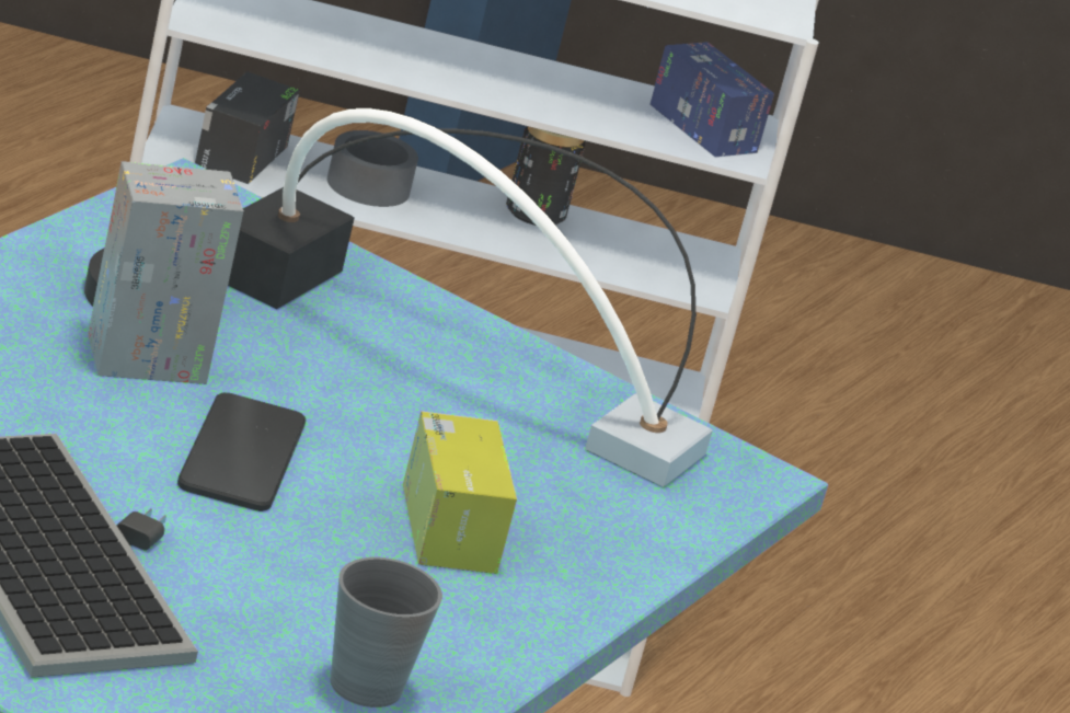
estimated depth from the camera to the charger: 2.85 meters
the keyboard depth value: 2.78 meters
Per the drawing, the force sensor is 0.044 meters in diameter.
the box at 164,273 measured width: 0.11 meters
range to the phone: 3 meters
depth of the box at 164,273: 3.03 meters
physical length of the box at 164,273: 0.18 meters
